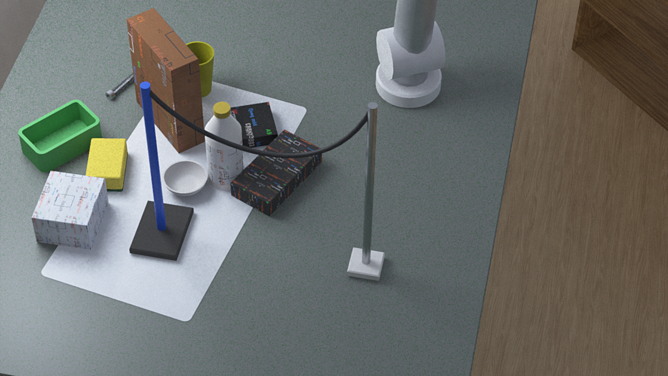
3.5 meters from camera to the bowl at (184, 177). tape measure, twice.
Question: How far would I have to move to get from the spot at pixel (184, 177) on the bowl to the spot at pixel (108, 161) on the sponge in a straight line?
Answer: 0.2 meters.

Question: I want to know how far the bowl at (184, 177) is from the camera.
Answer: 3.5 meters.

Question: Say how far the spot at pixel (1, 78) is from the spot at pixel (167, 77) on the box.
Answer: 1 meter.

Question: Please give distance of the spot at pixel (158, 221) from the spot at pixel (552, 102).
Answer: 2.2 meters.

